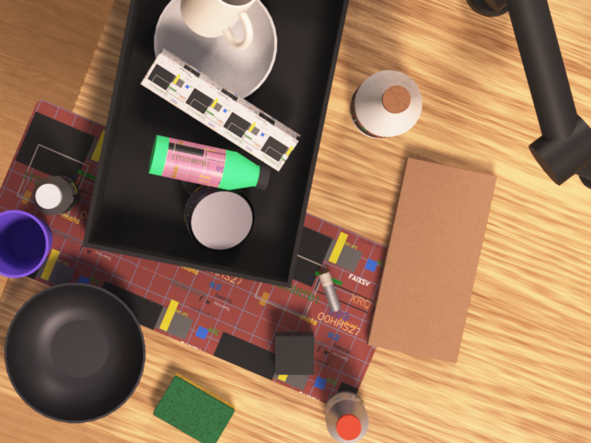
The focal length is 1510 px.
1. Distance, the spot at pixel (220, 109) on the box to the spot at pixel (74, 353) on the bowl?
Somewhere around 0.37 m.
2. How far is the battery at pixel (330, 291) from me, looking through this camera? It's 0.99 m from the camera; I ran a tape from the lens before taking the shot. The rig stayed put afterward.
0.99 m from the camera.
